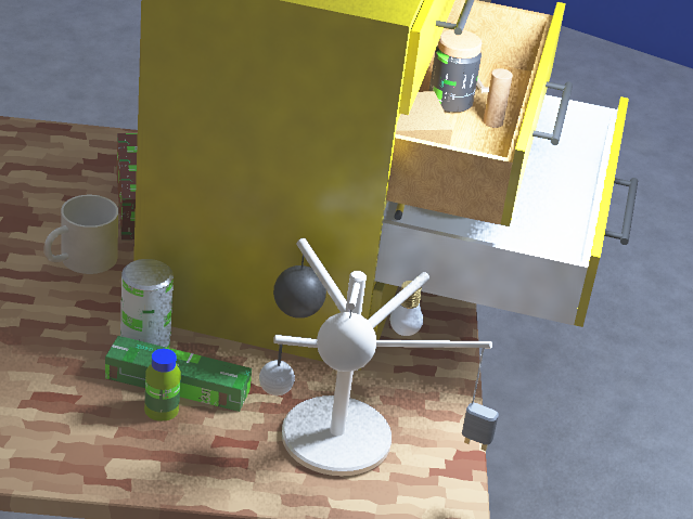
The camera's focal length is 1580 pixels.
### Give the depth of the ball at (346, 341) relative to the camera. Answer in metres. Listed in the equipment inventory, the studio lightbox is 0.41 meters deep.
It's roughly 1.74 meters from the lens.

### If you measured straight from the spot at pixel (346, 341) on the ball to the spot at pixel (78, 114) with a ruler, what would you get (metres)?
Just about 2.71 meters.

